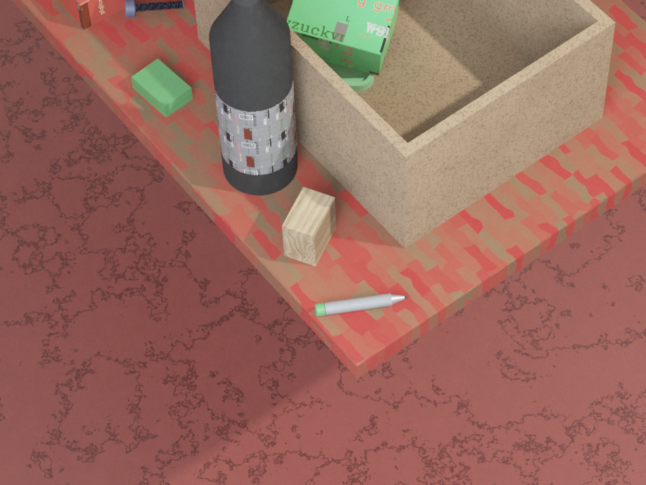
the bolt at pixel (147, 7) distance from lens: 8.4 ft
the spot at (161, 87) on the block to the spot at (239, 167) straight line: 0.6 ft
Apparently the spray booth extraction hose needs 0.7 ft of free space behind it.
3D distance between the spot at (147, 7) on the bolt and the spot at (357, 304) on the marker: 1.7 ft
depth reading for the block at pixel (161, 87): 8.1 ft
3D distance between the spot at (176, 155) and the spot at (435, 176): 1.1 ft
